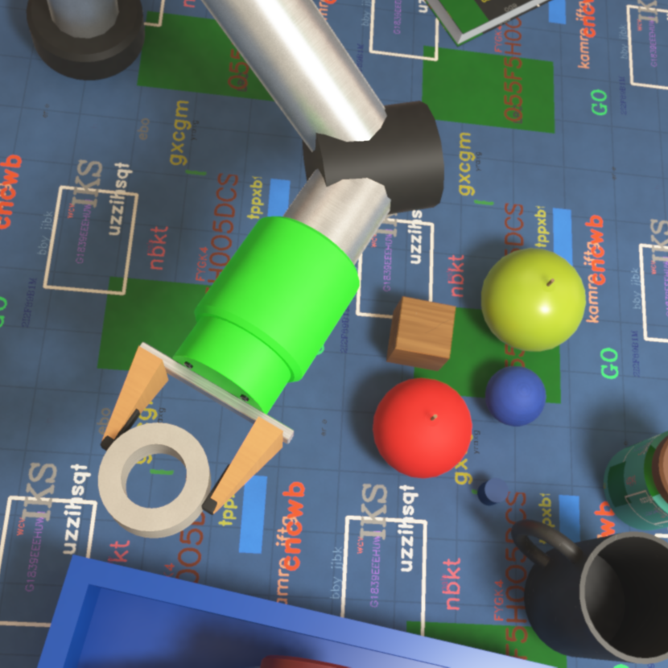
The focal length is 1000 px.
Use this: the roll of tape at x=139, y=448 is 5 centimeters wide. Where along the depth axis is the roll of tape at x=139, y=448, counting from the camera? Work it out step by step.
Physical size = 5.0 cm (as stated)
Endpoints: (108, 511), (202, 449)
Size in pixels = sqrt((202 - 108)^2 + (511 - 449)^2) = 113 px
Distance from the camera = focal length * physical size / size in pixels = 1000 * 5.0 / 113 = 44.2 cm
